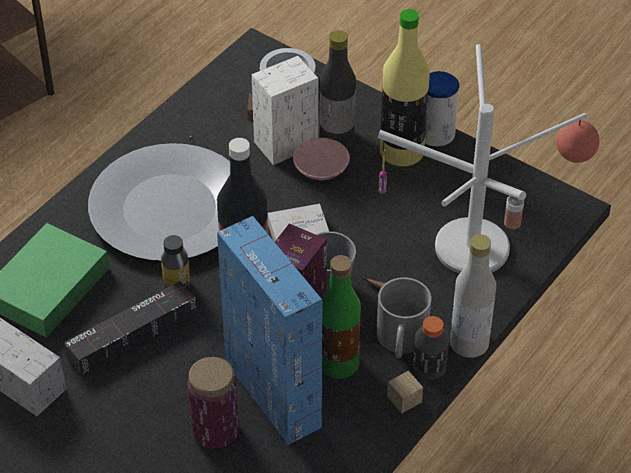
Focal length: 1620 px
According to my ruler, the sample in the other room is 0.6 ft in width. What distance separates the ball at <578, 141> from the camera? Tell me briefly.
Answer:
Roughly 8.1 ft.
